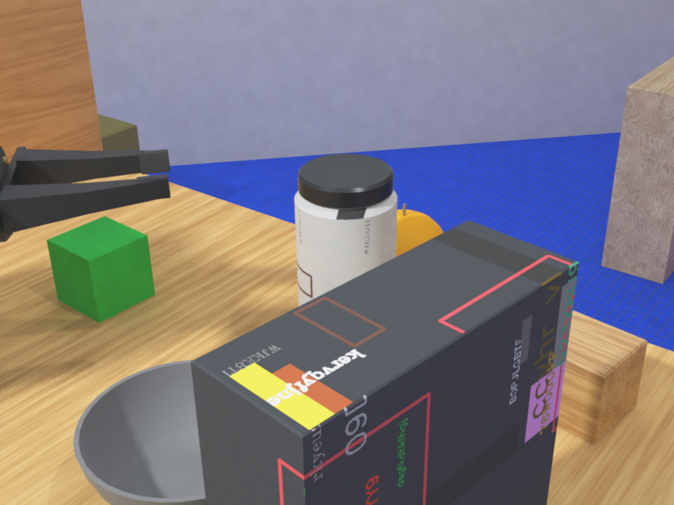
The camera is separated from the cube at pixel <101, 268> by 691 millimeters.
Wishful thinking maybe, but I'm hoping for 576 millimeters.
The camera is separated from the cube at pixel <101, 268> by 691 millimeters.
